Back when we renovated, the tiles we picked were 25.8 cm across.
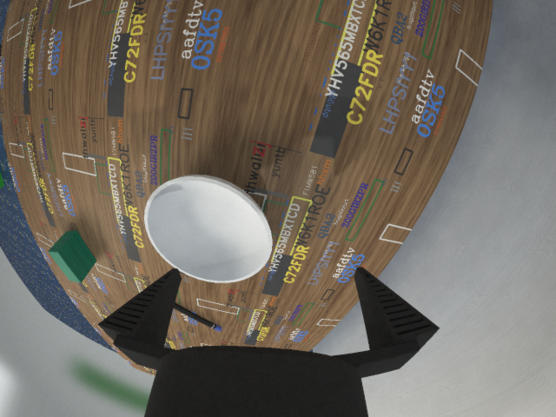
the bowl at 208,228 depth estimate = 18.8 cm
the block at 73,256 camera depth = 19.1 cm
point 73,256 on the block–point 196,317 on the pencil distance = 19.7 cm
